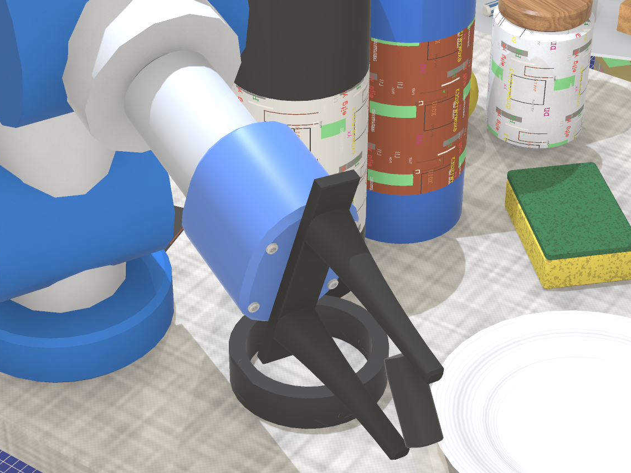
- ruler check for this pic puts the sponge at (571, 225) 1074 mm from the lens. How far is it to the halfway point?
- That comes to 537 mm.
